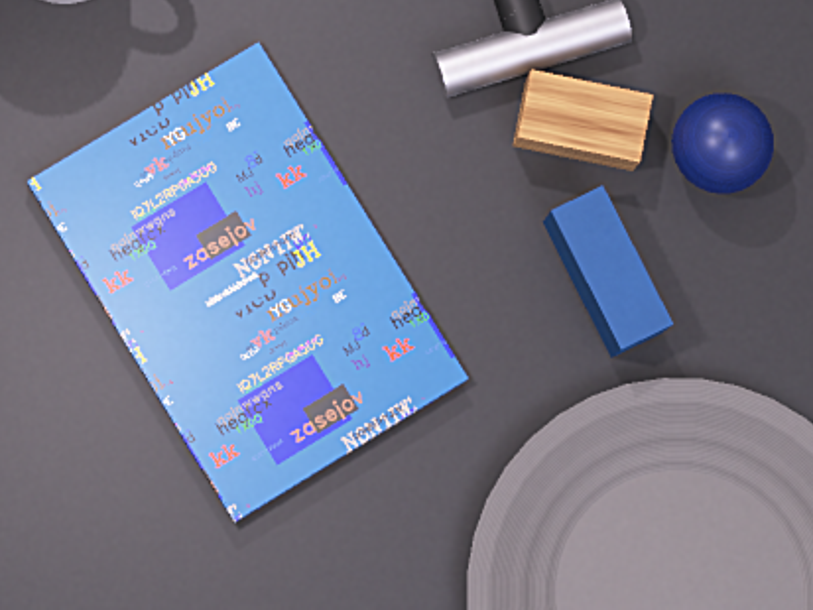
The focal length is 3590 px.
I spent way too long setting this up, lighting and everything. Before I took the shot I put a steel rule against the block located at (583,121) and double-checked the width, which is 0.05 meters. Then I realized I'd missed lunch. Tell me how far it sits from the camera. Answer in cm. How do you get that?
Actual span = 5.0 cm (given)
Opposite edges: (574, 159), (590, 83)
Apparent span = sqrt((590 - 574)^2 + (159 - 83)^2) = 78 px
Distance from the camera = focal length * actual span / apparent span = 3590 * 5.0 / 78 = 230.1 cm
